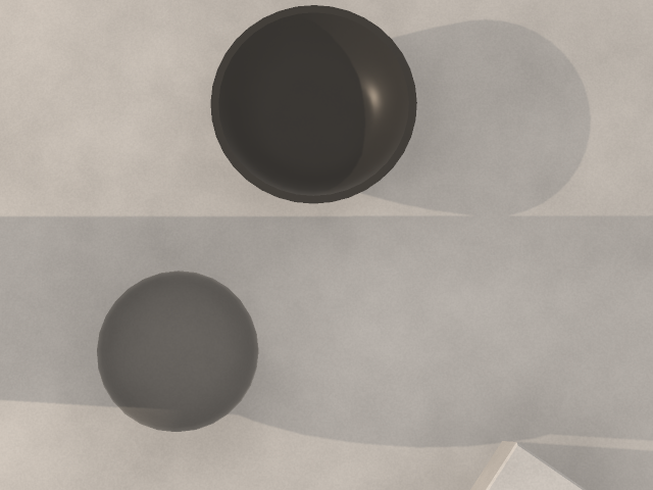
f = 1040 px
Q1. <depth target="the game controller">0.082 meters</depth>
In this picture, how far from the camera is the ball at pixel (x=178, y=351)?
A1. 0.342 meters.

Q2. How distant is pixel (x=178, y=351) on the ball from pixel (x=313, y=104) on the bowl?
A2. 0.122 meters.

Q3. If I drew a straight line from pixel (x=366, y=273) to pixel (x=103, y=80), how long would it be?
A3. 0.131 meters.

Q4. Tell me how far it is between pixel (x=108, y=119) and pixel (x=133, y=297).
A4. 0.093 meters.

